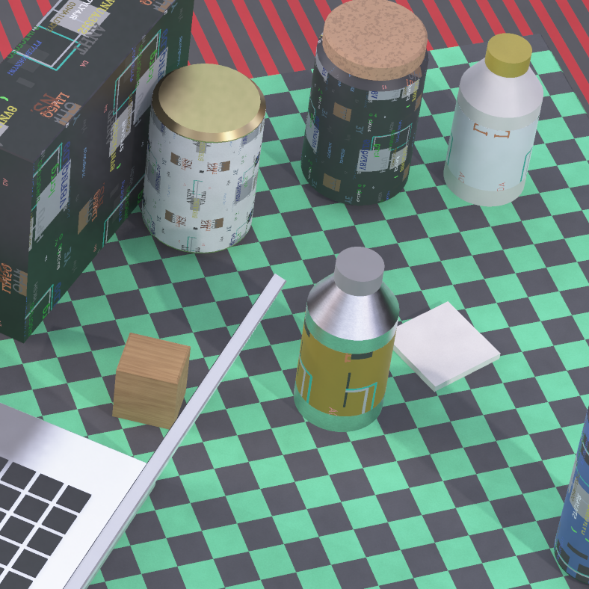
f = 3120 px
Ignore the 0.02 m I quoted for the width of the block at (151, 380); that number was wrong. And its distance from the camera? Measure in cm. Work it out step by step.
Real span ≈ 4.4 cm
Endpoints: (116, 373), (185, 389)
Apparent span = √((185 − 116)² + (389 − 373)²) = 71 px
Depth = focal length × real span ÷ apparent span = 3120 × 4.4 ÷ 71 = 193.4 cm
